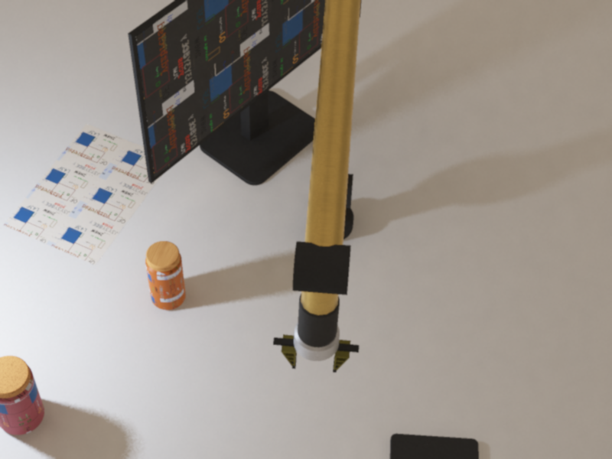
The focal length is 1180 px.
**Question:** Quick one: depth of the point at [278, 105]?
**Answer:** 2.47 m

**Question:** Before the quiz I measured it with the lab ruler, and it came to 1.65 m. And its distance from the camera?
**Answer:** 1.65 m

